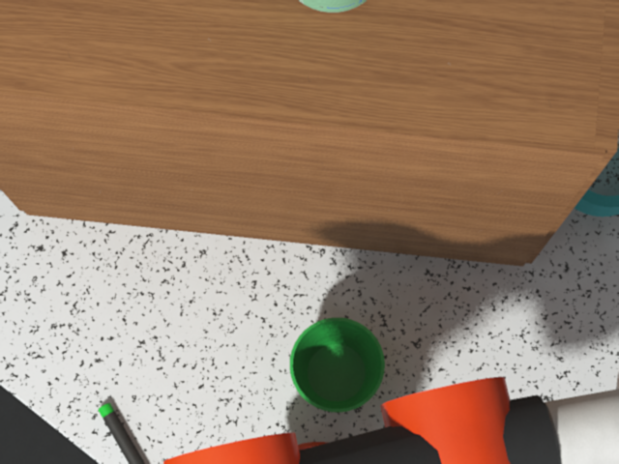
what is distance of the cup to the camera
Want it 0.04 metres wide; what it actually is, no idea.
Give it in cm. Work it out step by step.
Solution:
True span ≈ 8.6 cm
Edge pixels: (303, 331), (370, 397)
Span in the image = √((370 − 303)² + (397 − 331)²) = 94 px
Focal length ≈ 1690 px
Distance from the camera = focal length × true span / span in the image = 1690 × 8.6 / 94 = 154.6 cm
